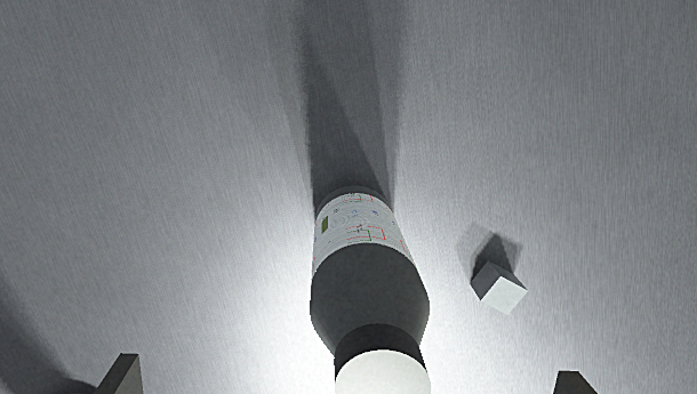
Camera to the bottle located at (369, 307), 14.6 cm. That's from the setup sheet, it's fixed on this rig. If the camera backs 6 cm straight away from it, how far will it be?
20.6 cm
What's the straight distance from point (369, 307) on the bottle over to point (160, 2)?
around 19.4 cm
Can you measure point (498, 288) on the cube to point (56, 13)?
around 30.1 cm
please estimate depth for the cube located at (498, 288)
around 25.8 cm
